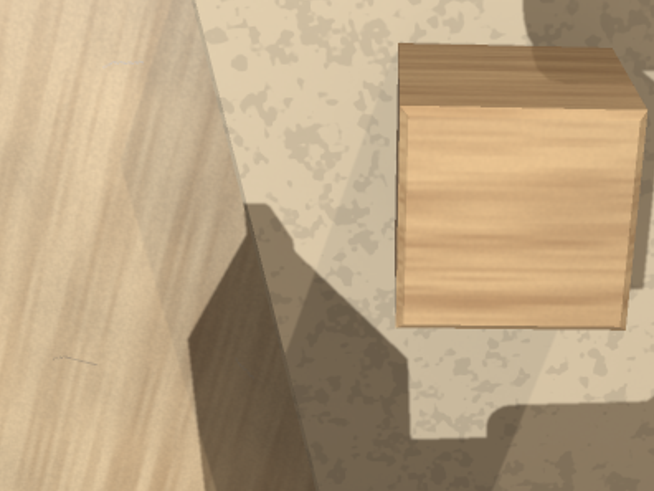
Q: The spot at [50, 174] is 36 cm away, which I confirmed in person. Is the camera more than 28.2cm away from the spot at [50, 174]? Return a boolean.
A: true
